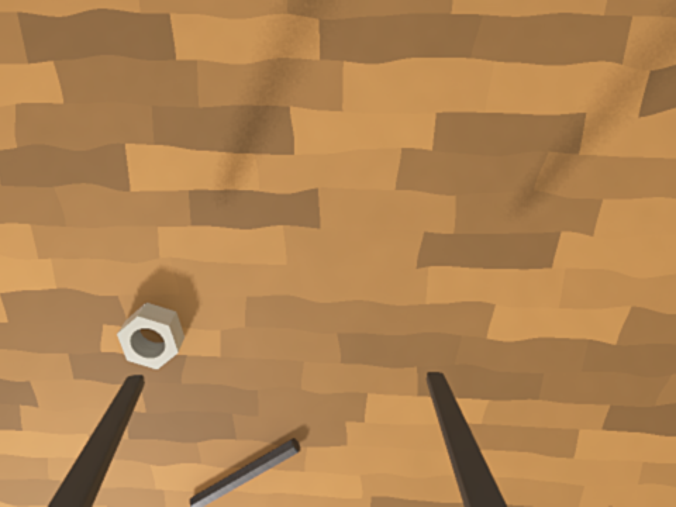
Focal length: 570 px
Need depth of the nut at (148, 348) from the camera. About 20.5cm.
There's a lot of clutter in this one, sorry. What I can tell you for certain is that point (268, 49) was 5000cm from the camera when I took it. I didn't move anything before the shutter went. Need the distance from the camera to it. Roughly 16.8cm. The 5000cm figure must have the wrong number or unit.
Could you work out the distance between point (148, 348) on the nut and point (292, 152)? About 9cm.
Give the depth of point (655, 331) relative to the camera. About 20.7cm.
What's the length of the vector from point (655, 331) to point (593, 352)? About 2.1cm.
